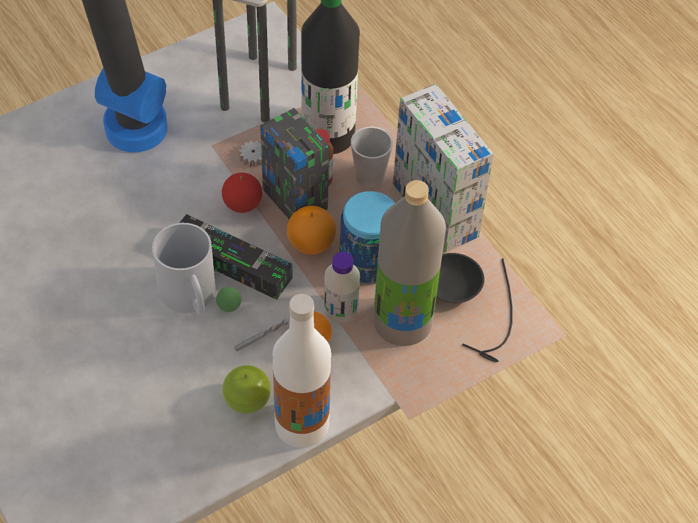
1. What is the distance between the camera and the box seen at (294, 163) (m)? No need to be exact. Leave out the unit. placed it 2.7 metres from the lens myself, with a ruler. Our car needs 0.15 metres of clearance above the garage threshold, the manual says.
2.7
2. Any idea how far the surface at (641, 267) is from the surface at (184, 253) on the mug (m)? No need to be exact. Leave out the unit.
1.7
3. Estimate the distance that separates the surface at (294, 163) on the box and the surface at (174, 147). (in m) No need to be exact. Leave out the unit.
0.4
